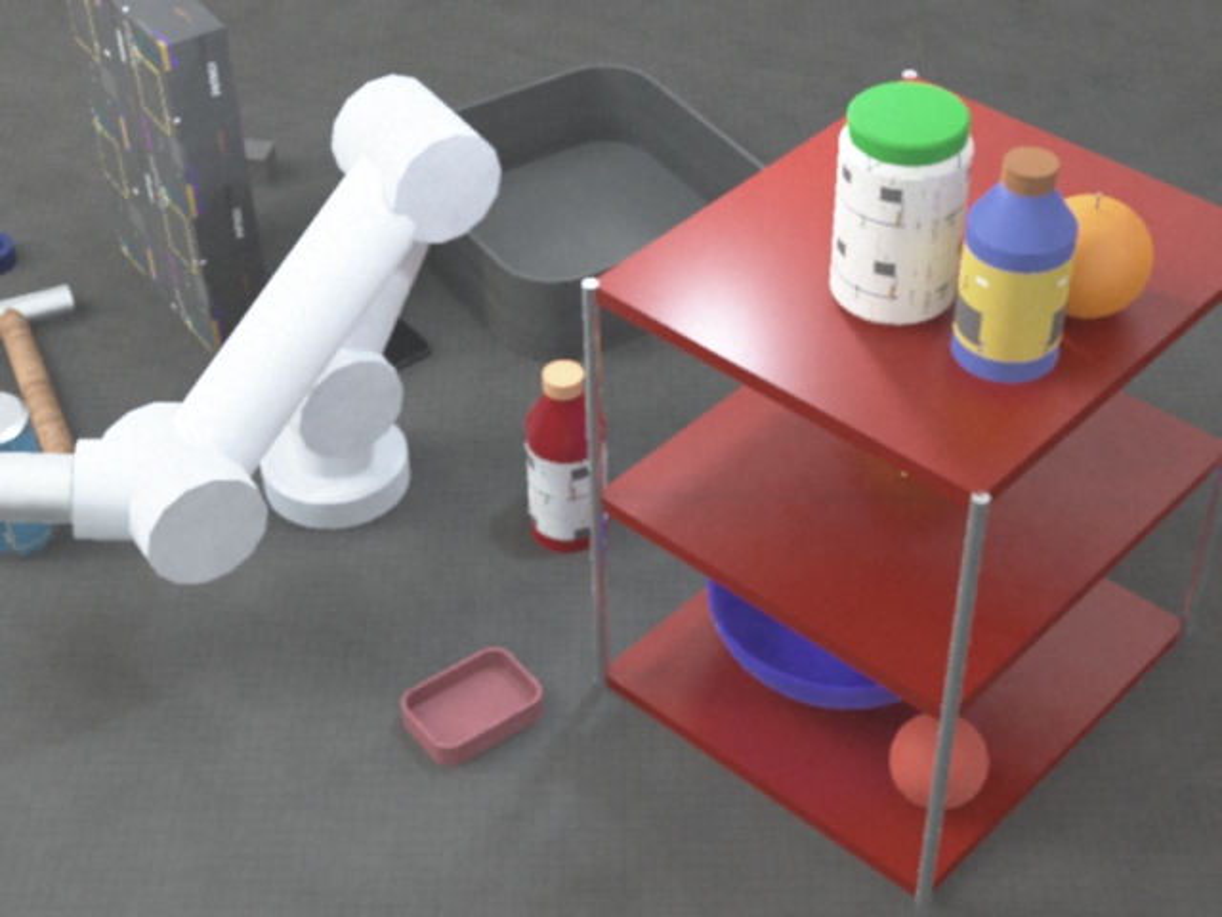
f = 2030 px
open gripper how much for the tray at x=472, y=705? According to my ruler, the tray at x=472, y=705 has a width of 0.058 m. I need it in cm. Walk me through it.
True size = 5.8 cm (from the question)
There's nothing to calculate: the width is 5.8 cm.
